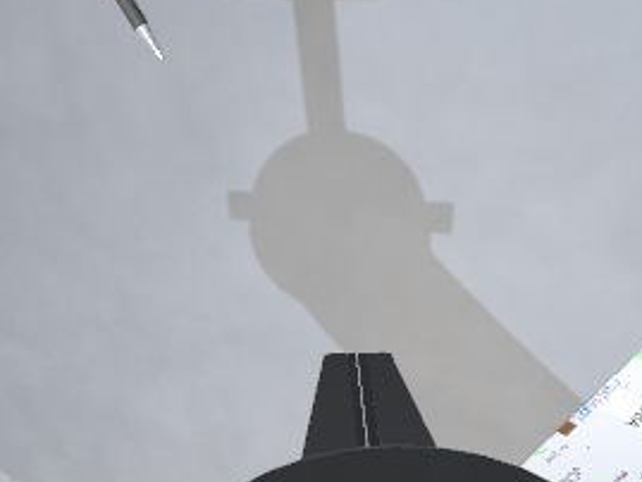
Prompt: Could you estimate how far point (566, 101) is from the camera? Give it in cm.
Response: Approximately 21.1 cm.

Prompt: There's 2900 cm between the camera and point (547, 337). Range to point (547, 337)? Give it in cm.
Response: That 2900 cm doesn't fit this picture. I'd estimate 26 cm.

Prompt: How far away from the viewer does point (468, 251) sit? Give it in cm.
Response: Approximately 24.9 cm.

